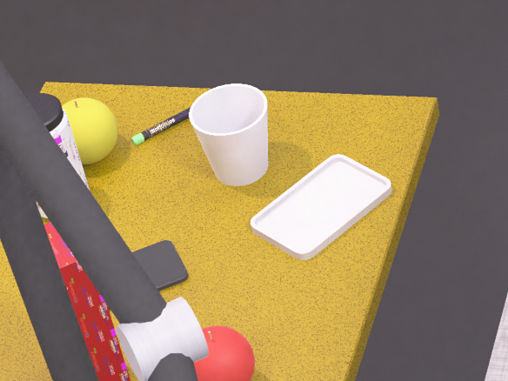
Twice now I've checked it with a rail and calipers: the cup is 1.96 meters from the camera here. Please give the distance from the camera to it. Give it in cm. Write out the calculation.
Depth = 196.0 cm (your figure)
Answer: 196.0 cm
